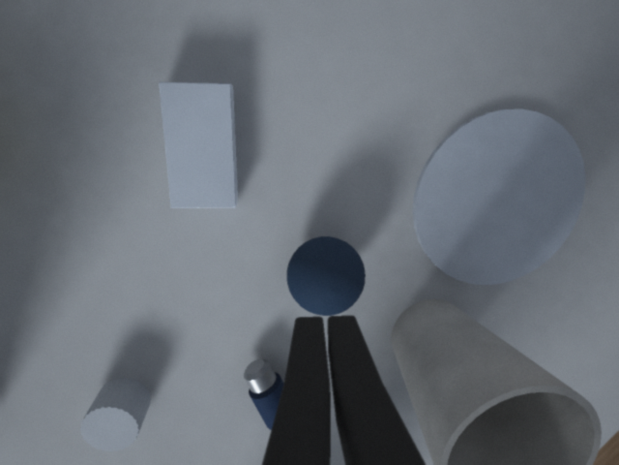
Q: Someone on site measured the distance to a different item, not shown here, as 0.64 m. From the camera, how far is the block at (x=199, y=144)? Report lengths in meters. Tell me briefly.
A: 0.171 m, roughly.
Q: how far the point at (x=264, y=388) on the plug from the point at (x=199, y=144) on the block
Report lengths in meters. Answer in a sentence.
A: That's roughly 0.134 m.
